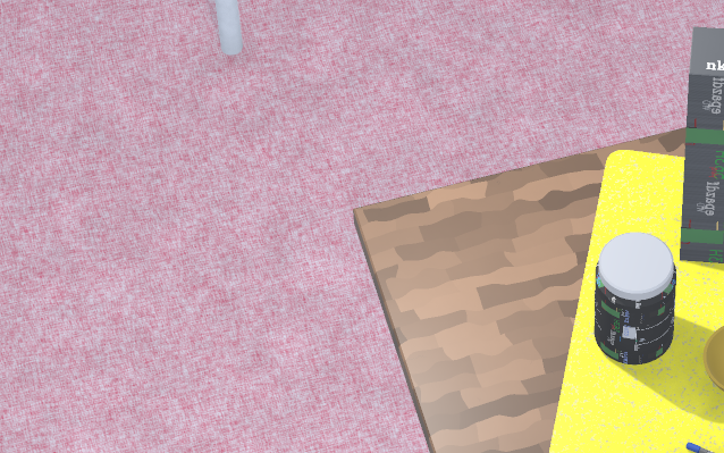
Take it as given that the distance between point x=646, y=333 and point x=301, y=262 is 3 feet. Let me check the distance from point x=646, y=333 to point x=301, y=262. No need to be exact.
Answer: 3 feet.
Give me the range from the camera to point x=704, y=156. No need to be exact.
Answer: 9 feet.
